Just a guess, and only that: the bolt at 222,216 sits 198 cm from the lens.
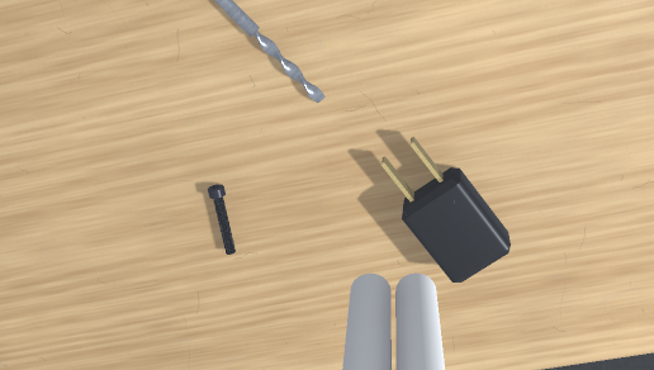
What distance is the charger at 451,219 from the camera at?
29.1 cm
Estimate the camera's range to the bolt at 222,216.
31.4 cm
